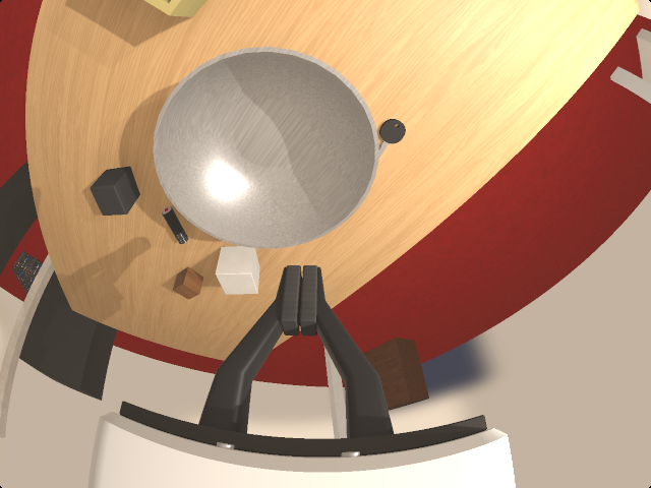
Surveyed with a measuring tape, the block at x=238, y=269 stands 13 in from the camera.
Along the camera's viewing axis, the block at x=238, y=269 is 13 in out.
